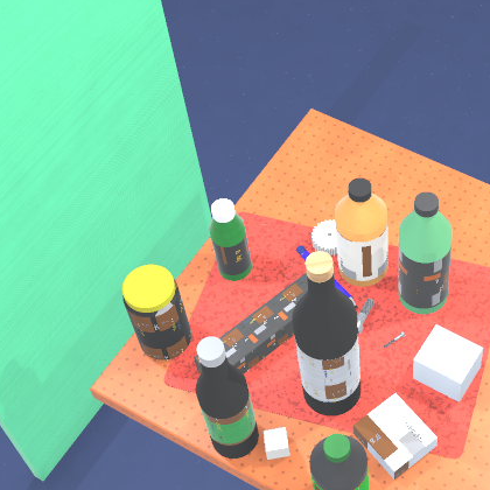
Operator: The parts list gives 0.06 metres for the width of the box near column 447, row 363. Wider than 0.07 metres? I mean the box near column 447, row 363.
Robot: No
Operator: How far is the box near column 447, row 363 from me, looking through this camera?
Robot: Depth: 1.1 metres.
